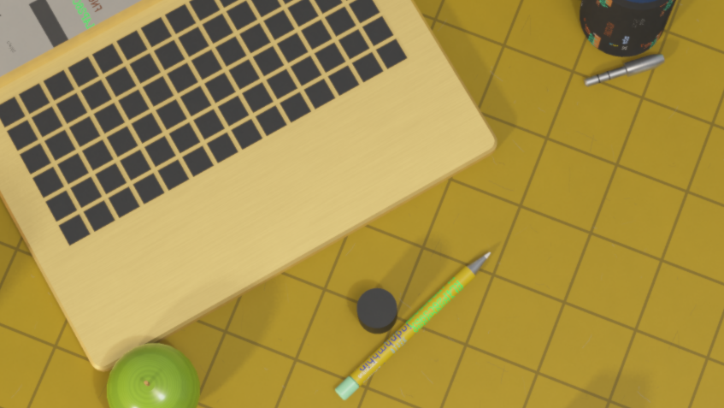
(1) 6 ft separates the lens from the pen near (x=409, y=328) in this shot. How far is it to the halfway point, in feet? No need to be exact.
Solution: 3
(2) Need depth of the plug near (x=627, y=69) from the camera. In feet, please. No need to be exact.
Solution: 6
